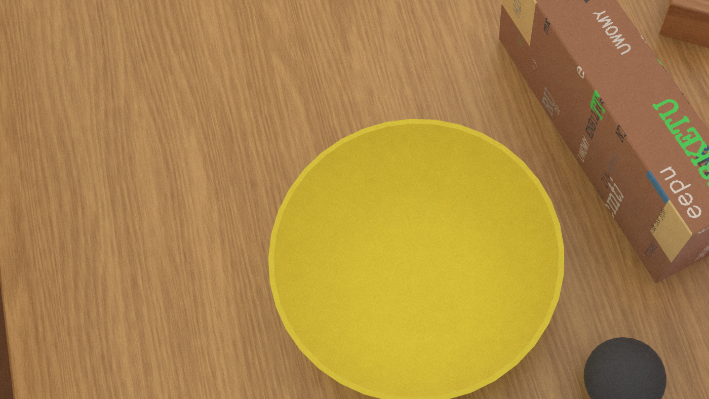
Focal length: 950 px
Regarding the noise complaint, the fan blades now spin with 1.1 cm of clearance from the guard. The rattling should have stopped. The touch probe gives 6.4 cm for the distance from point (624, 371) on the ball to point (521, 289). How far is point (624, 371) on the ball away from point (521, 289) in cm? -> Straight line: 6.4 cm.
